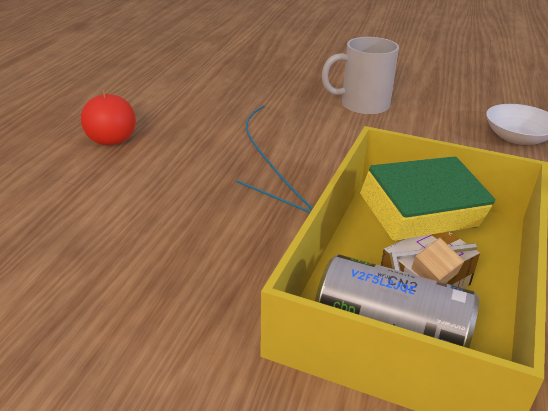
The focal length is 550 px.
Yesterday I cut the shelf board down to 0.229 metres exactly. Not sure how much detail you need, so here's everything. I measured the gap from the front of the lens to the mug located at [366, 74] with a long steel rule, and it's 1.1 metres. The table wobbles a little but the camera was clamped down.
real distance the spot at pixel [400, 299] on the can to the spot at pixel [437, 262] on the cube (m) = 0.075
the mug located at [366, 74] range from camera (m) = 1.1
